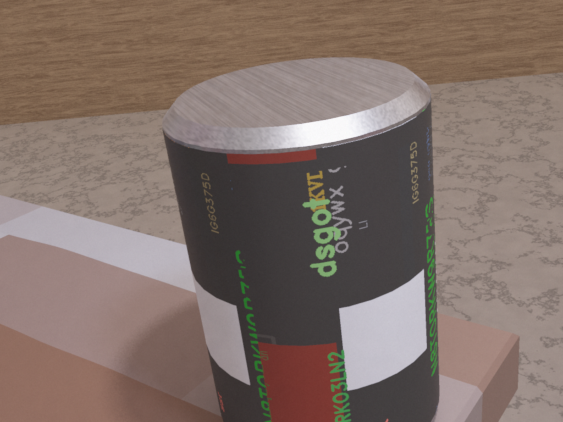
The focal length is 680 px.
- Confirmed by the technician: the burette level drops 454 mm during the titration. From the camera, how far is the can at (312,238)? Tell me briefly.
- In camera coordinates, the can at (312,238) has a depth of 166 mm.
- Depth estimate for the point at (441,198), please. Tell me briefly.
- The point at (441,198) has a depth from the camera of 2230 mm.
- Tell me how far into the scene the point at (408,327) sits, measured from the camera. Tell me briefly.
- The camera sees the point at (408,327) at a depth of 188 mm.
